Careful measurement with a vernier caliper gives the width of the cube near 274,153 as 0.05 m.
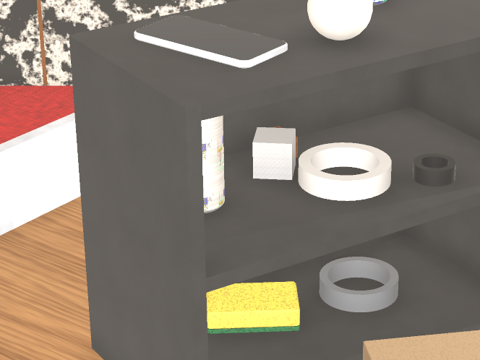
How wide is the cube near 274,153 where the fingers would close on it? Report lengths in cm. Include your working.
True size = 5.0 cm (given)
No estimate is needed, so the answer is 5.0 cm.
